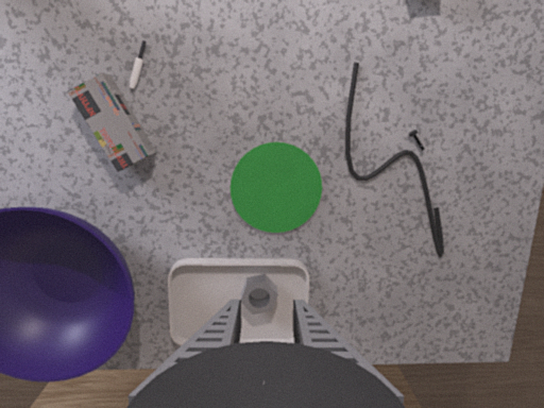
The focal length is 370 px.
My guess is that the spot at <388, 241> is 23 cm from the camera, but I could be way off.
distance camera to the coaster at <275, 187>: 42 cm
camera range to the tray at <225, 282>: 44.6 cm
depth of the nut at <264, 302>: 44.4 cm
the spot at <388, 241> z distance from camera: 44.7 cm
